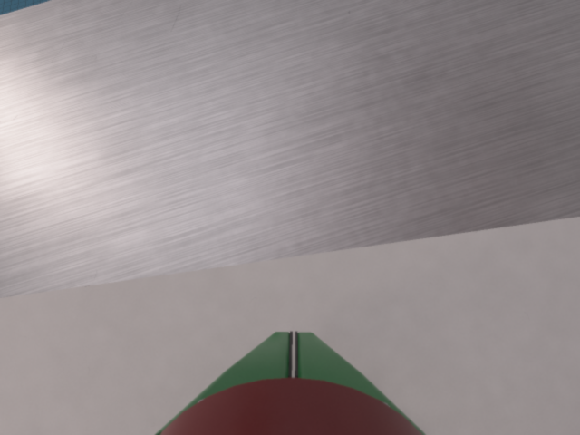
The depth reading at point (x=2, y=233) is 208 millimetres.
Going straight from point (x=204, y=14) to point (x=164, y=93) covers 73 millimetres.
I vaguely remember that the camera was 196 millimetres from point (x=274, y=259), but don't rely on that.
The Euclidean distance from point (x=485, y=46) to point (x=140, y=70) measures 207 millimetres.
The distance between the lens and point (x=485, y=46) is 225 millimetres.
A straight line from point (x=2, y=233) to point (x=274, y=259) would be 146 millimetres long.
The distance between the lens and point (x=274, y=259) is 181 millimetres.
